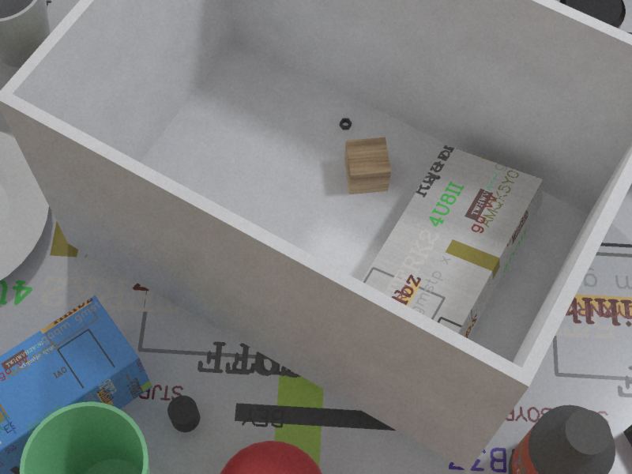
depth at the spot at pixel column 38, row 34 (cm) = 87
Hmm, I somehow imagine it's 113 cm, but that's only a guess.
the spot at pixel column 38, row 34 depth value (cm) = 87
